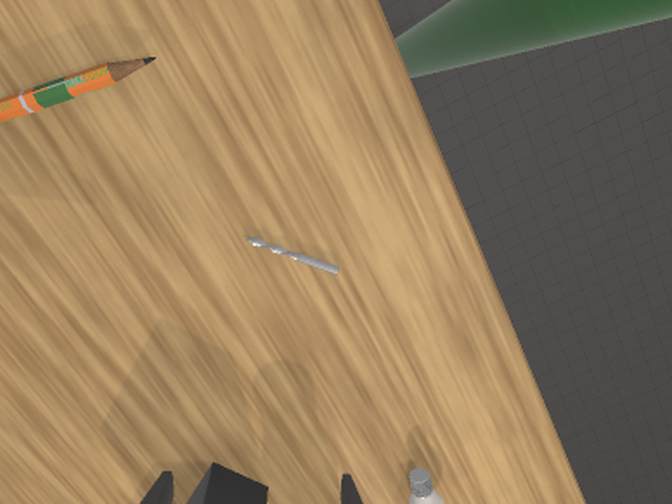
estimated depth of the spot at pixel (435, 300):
11.9 inches
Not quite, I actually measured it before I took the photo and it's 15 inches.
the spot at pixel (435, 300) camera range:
15 inches
